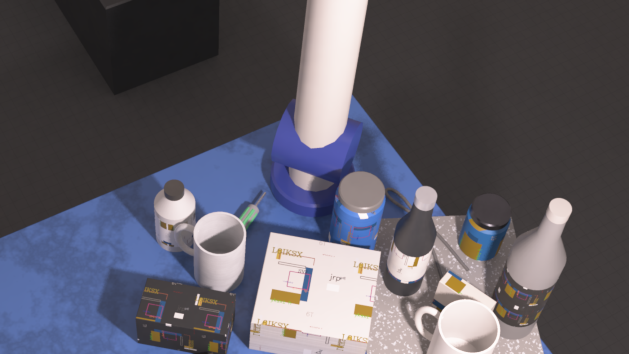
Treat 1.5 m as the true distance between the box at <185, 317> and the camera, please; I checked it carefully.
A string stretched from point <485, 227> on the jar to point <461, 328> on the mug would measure 0.15 m.
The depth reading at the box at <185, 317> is 1.5 m.
